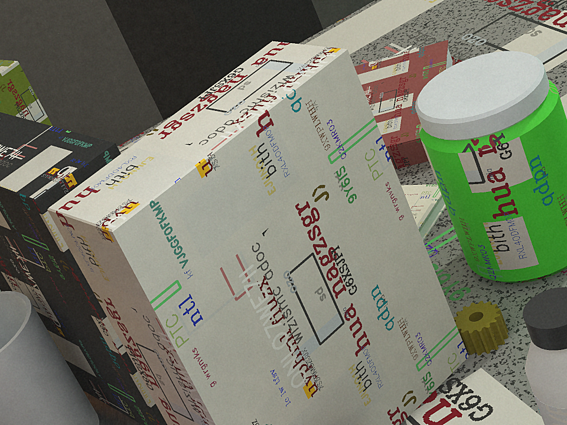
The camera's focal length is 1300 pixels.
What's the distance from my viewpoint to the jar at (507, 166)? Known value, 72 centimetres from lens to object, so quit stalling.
72 centimetres
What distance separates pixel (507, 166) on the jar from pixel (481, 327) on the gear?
9.1 centimetres
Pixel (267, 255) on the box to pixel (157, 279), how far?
6.3 centimetres
